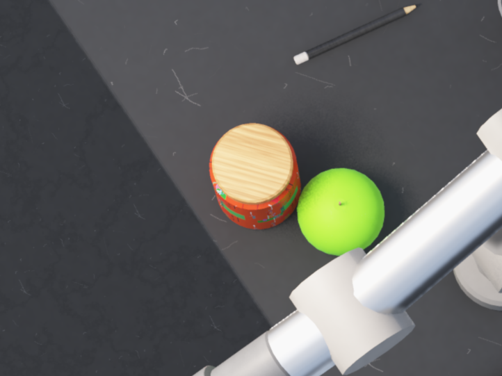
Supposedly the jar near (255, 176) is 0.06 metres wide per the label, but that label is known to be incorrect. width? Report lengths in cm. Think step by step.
Depth ≈ 343.0 cm
Opposite edges: (212, 184), (297, 168)
Size in the image = √((297 − 212)² + (184 − 168)²) = 86 px
Focal length ≈ 3750 px
True size = depth × size in the image / focal length = 343.0 × 86 / 3750 = 7.9 cm
